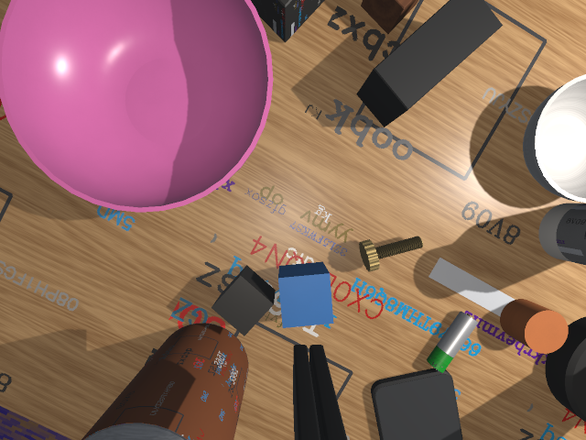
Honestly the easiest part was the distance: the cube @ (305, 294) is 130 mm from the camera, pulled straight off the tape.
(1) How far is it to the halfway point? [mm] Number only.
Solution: 65
